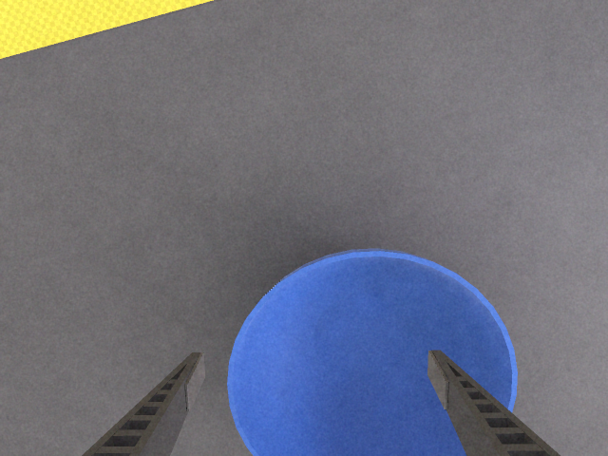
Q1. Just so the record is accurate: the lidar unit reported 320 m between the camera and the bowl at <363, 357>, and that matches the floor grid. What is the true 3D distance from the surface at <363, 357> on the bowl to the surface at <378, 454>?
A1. 64 millimetres

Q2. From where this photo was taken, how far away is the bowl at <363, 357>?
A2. Roughly 325 millimetres. The 320 m figure must have the wrong number or unit.

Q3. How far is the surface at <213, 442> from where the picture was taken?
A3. 349 millimetres

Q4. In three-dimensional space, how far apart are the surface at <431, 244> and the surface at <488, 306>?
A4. 72 millimetres

